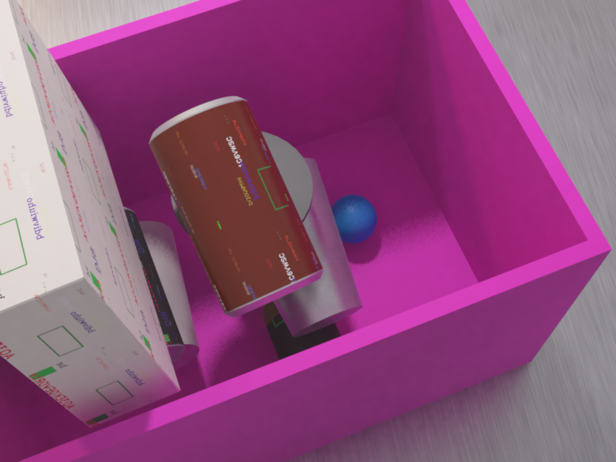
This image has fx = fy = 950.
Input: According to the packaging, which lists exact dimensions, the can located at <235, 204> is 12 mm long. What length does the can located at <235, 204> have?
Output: It looks closer to 12.1 cm, so I'd double-check that 12 mm.
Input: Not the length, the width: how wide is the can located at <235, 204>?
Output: Approx. 6.4 cm.
